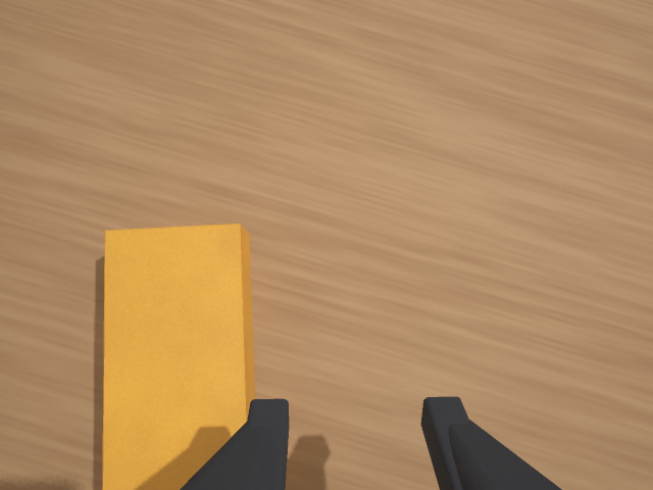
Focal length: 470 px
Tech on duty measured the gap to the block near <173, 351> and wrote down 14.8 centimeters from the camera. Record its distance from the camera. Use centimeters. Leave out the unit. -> 14.8
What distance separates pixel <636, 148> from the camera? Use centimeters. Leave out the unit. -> 18.4
